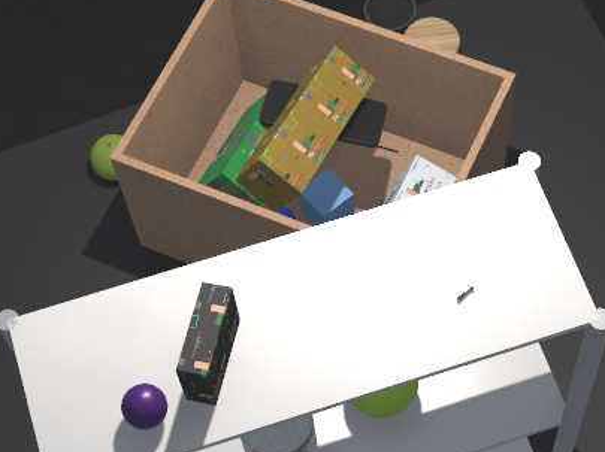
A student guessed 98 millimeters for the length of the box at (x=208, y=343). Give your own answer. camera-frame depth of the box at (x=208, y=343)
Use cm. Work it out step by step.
Physical size ≈ 10.3 cm
Edge pixels: (192, 401), (224, 287)
Apparent size = √((224 - 192)² + (401 - 287)²) = 118 px
Focal length ≈ 1410 px
Depth = focal length · physical size / apparent size = 1410 · 10.3 / 118 = 123.1 cm
